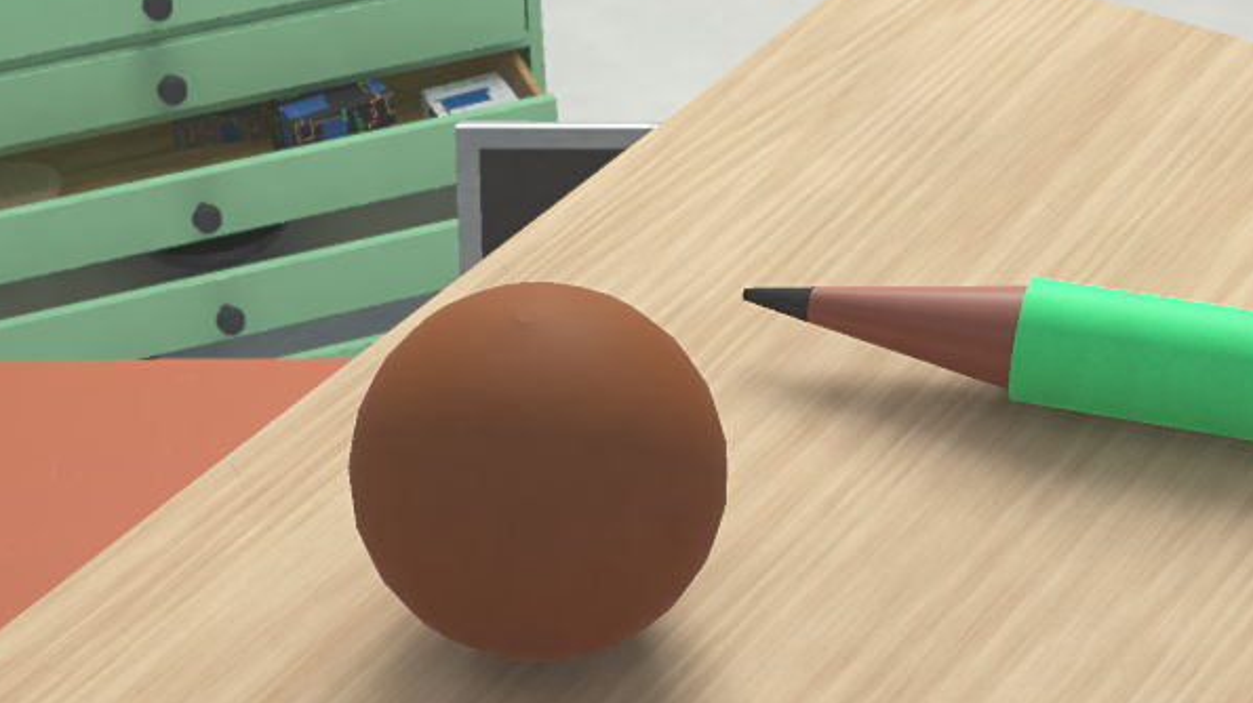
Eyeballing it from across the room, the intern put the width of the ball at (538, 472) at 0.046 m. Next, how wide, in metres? approx. 0.041 m
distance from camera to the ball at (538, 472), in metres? approx. 0.255 m
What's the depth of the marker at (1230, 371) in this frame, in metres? approx. 0.299 m
